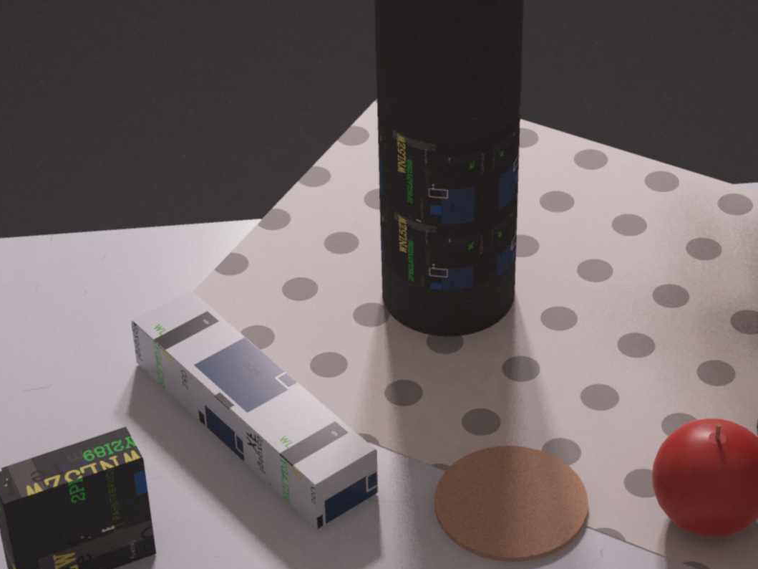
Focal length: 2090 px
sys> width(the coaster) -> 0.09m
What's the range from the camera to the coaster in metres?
1.23m
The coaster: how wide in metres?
0.09m
